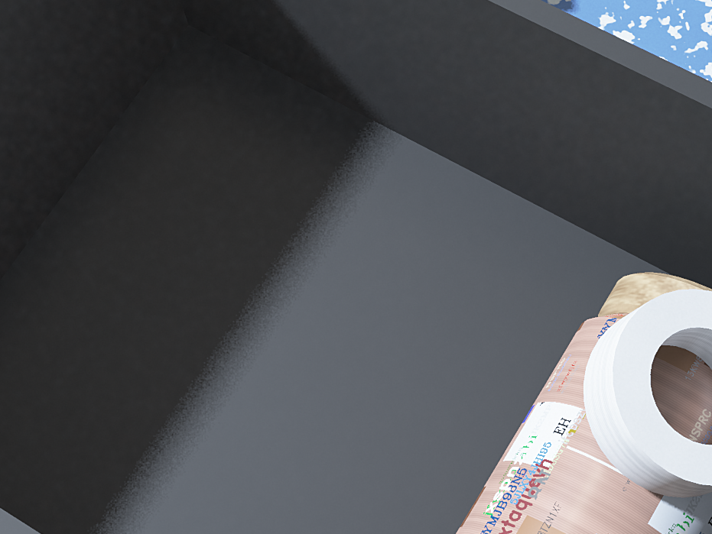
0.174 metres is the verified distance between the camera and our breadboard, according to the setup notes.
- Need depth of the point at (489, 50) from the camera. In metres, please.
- Estimated at 0.46 metres.
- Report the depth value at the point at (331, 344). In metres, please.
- It's roughly 0.525 metres from the lens.
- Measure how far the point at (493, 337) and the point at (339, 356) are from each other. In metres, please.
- The distance is about 0.052 metres.
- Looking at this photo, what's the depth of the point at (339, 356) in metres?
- 0.523 metres or so.
